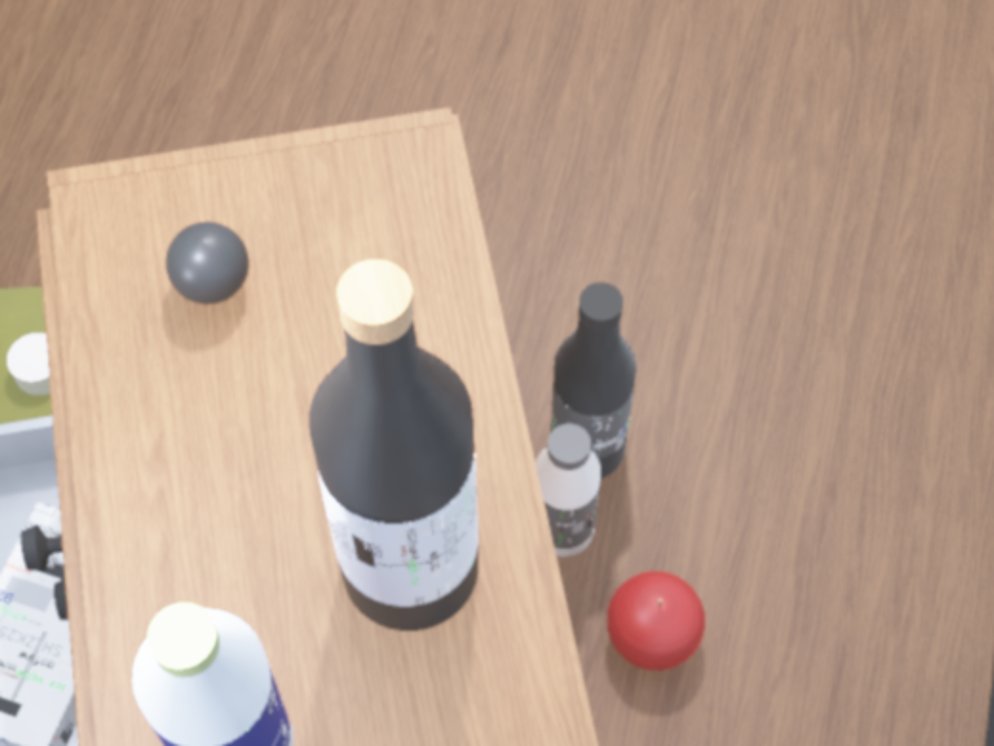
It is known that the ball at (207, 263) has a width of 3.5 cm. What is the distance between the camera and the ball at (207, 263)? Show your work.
Physical size ≈ 3.5 cm, as given
Edge pixels: (178, 291), (235, 234)
Apparent size = √((235 − 178)² + (291 − 234)²) = 81 px
Focal length ≈ 1760 px
Distance = focal length × physical size / apparent size = 1760 × 3.5 / 81 = 76.0 cm
